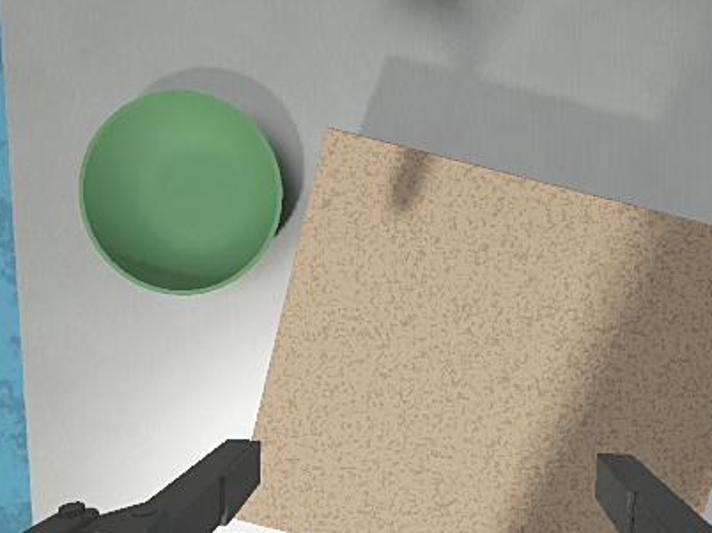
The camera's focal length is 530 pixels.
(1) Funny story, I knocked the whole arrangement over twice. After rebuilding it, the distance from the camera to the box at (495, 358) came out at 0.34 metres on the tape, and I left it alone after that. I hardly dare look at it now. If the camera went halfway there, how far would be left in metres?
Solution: Going by the figure you gave, it's 0.17 metres.
